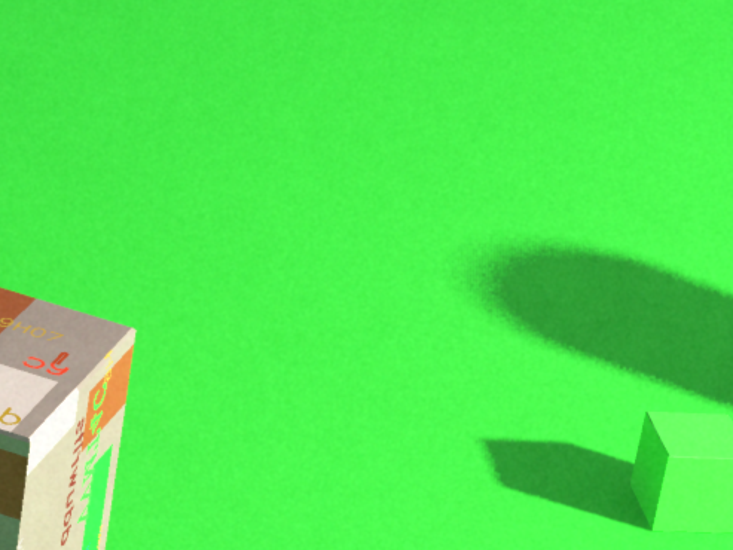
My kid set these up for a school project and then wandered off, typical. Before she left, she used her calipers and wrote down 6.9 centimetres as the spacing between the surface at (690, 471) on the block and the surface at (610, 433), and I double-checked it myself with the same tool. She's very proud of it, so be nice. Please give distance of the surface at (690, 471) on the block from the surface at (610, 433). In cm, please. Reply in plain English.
It comes to 6.9 centimetres.
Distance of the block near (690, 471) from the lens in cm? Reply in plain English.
Depth: 116.6 centimetres.
